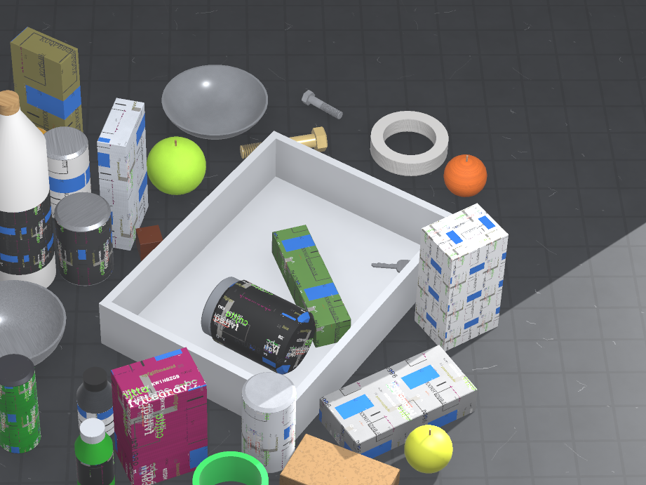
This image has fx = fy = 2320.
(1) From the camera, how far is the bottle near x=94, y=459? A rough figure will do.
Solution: 2.8 m.
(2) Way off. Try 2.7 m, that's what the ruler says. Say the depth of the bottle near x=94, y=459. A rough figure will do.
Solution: 2.7 m.
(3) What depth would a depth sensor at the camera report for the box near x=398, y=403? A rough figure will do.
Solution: 2.8 m.
